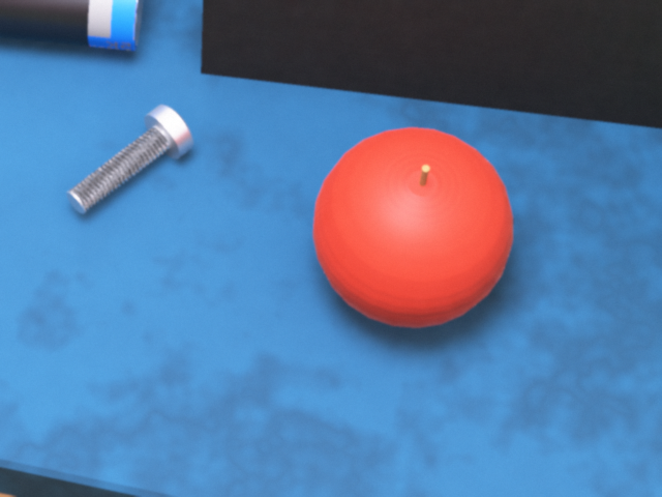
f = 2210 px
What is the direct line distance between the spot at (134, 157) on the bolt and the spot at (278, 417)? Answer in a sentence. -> A string stretched from the spot at (134, 157) on the bolt to the spot at (278, 417) would measure 11 centimeters.
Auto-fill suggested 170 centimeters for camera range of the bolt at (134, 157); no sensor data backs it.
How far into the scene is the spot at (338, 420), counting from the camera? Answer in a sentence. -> The z-distance from the camera to the spot at (338, 420) is 75 centimeters.
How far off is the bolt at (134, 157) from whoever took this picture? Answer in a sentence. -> The distance from the camera to the bolt at (134, 157) is 77 centimeters.
